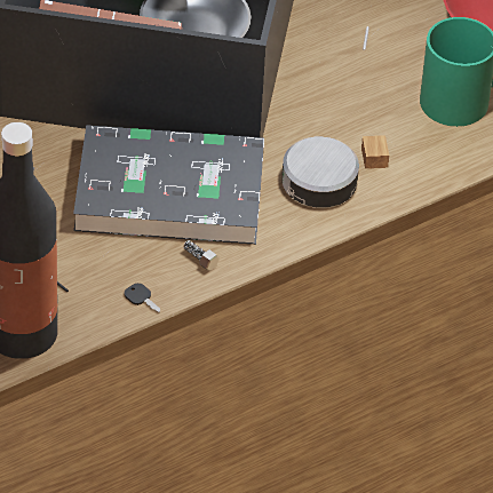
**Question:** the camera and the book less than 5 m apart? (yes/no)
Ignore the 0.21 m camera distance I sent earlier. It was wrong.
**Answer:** yes

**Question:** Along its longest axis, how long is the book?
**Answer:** 0.2 m

